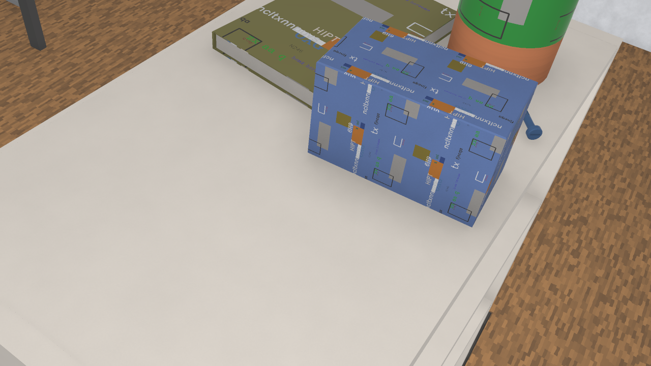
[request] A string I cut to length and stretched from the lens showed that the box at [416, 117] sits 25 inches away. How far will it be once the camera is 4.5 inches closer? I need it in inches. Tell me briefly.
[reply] That would be 20.5 inches.
